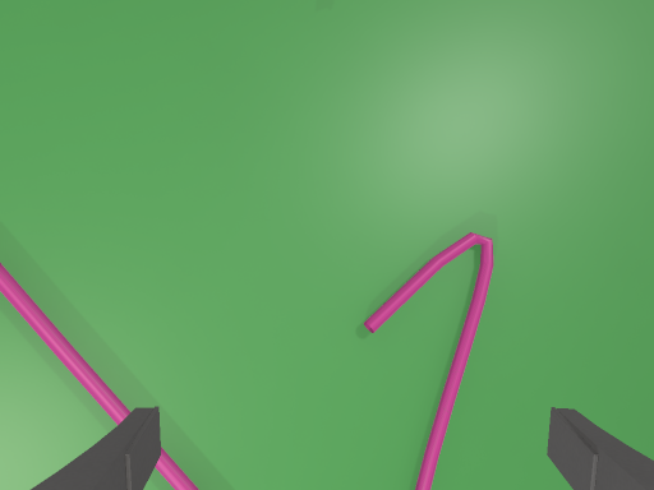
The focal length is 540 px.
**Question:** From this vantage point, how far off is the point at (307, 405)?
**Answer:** 211 millimetres

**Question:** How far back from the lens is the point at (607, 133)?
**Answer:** 276 millimetres

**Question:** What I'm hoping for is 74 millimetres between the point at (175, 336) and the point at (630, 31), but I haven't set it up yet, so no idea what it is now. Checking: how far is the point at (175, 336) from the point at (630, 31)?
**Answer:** 281 millimetres

